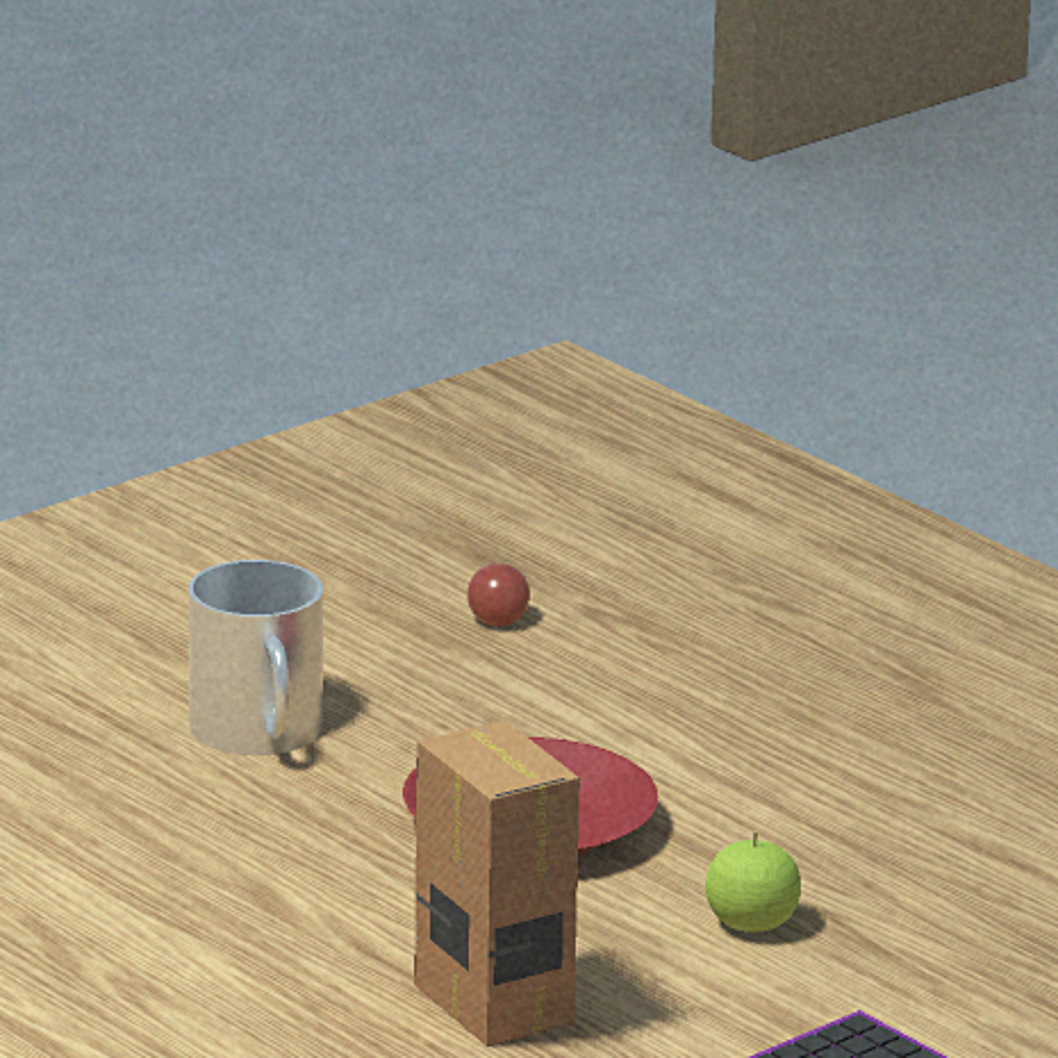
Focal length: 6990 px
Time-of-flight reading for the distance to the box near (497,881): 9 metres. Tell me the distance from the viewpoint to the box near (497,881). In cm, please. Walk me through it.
Distance from the camera ≈ 900.0 cm (your figure)
There's nothing to calculate: the depth is 900.0 cm.
